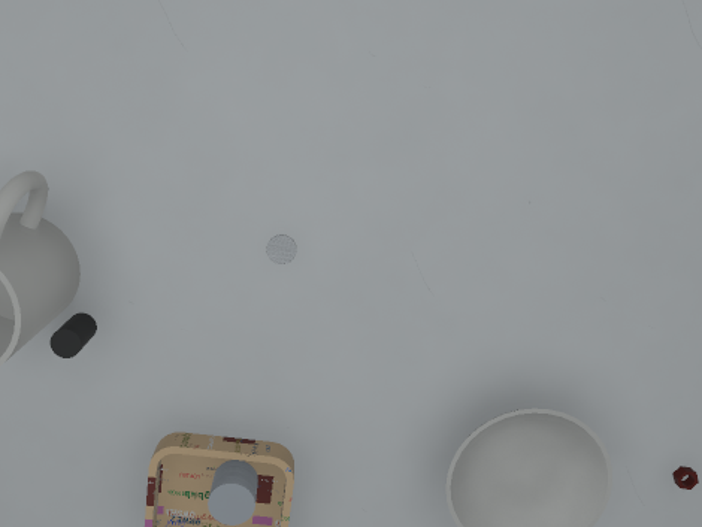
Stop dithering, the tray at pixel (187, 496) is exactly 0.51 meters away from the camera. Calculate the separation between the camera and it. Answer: 0.51 meters, as you mentioned.
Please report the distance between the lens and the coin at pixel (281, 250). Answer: It's 0.47 meters away.
